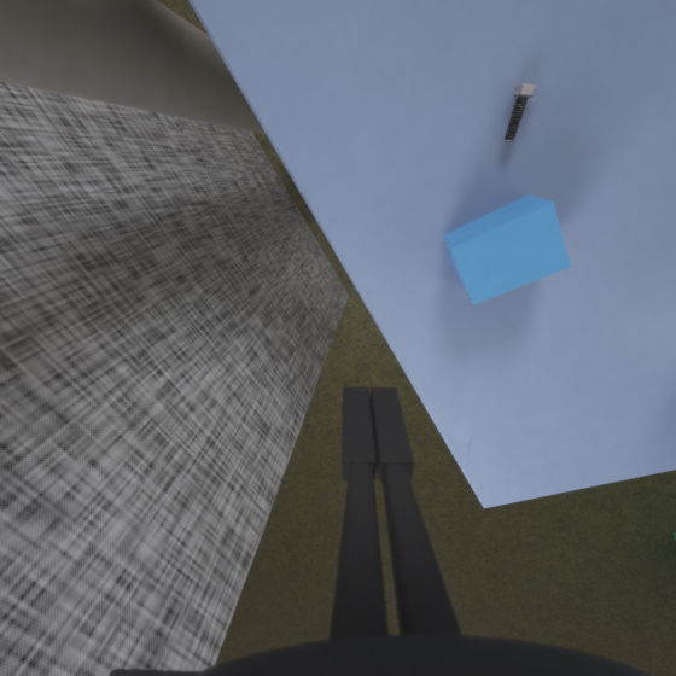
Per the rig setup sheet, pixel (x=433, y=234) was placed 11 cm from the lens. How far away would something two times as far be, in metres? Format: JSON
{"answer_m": 0.22}

